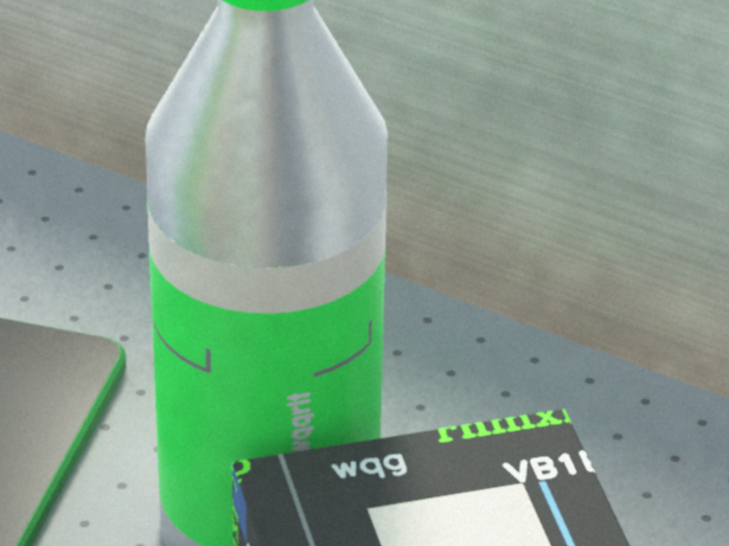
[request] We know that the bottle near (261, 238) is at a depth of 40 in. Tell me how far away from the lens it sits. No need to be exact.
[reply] 40 in
